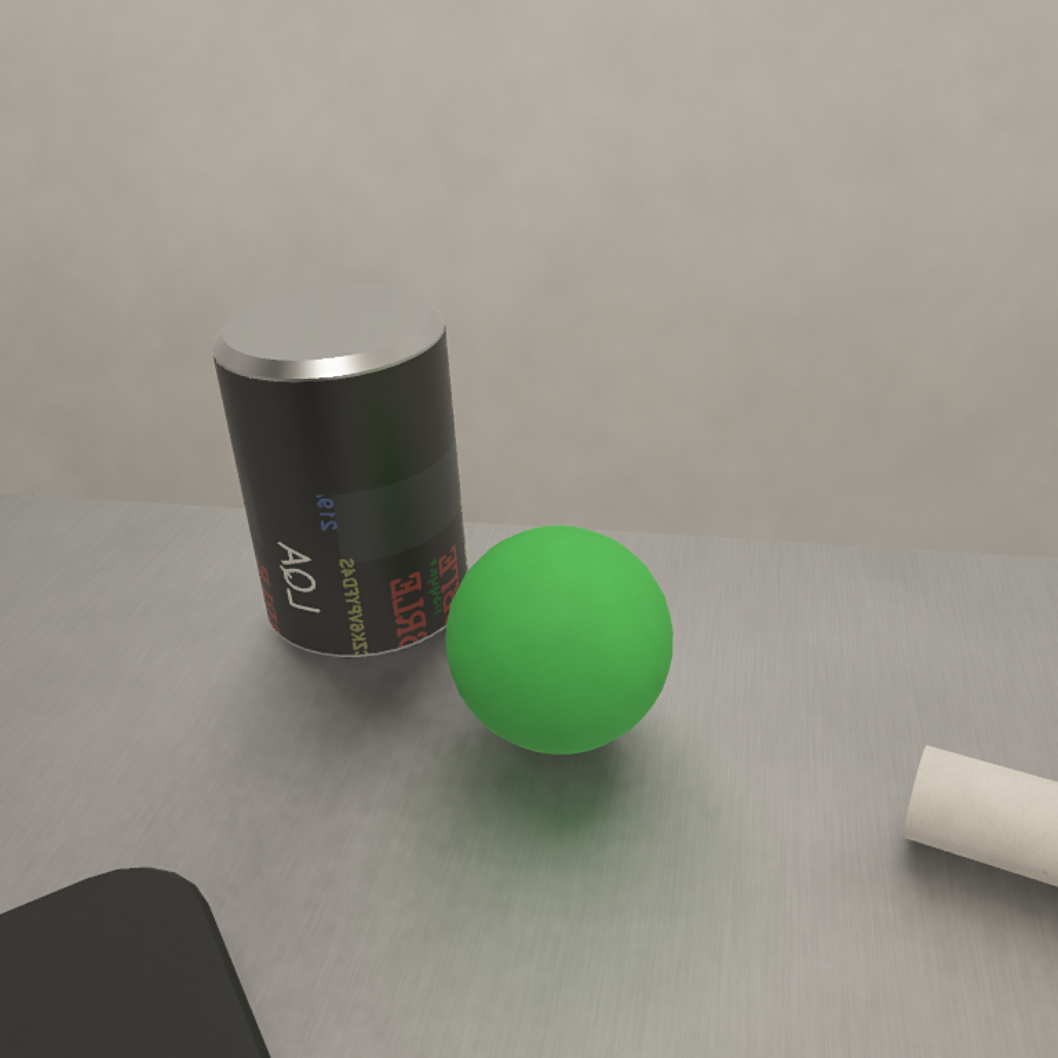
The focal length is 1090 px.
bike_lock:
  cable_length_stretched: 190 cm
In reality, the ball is 6.3 cm wide.
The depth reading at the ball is 29 cm.
